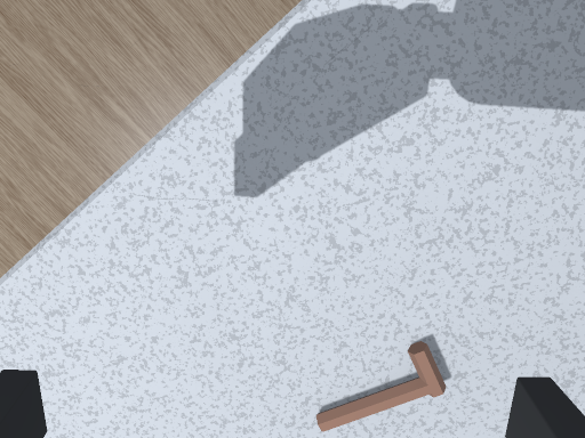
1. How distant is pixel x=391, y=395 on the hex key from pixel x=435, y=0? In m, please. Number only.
0.132
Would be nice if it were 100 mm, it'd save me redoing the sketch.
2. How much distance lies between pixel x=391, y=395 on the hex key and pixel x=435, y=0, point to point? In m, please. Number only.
0.132
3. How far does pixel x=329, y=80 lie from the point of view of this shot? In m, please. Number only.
0.163
